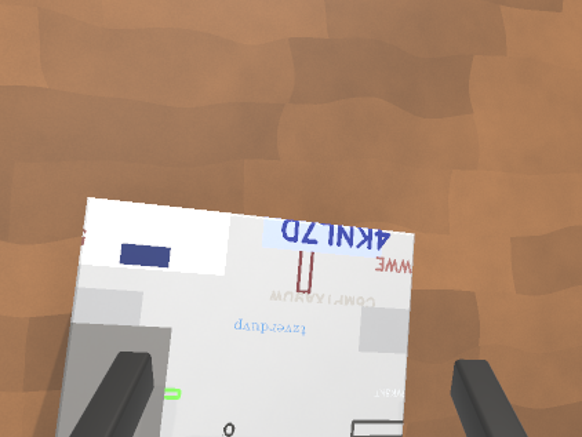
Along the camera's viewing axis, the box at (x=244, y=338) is 16.9 cm out.
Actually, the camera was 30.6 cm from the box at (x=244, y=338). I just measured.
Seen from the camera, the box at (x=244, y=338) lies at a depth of 30.6 cm.
